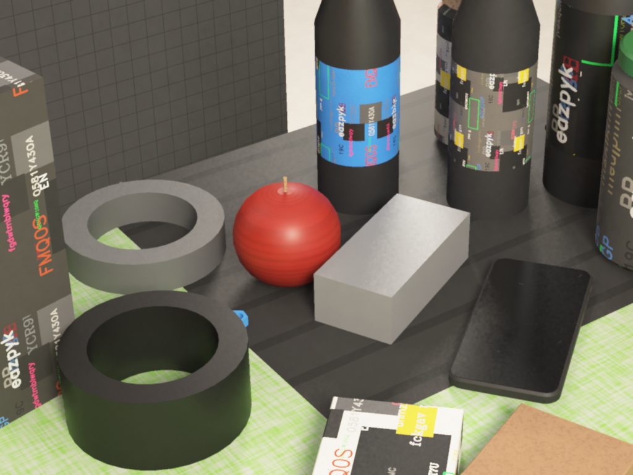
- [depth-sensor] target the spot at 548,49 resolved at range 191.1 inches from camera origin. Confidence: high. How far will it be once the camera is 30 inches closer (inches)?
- 161.1 inches
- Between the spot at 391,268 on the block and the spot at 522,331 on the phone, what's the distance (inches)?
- 5 inches
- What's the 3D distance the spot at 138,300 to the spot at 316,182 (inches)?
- 13.8 inches
